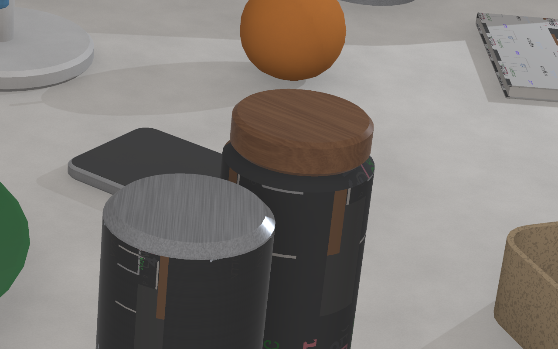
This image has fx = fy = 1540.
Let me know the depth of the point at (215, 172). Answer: It's roughly 88.3cm from the lens.
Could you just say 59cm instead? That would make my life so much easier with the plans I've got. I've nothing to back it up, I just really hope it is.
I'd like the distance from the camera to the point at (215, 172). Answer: That's 88.3cm.
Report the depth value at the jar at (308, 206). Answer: 62.3cm, roughly.
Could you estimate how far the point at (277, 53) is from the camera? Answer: It's about 100.9cm away.
